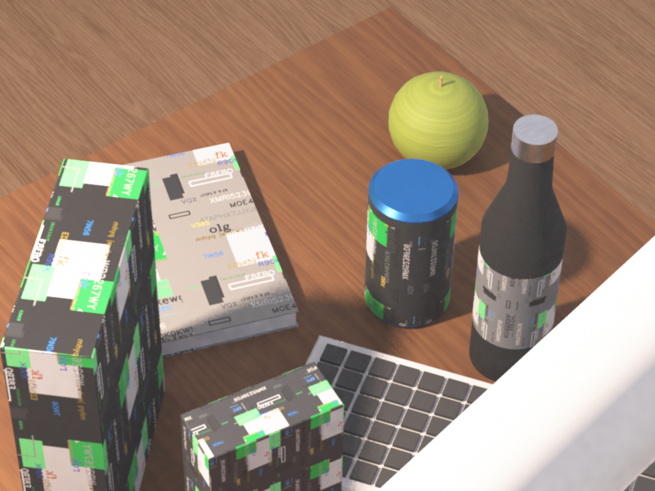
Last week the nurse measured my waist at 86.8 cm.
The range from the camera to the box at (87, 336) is 121.2 cm.
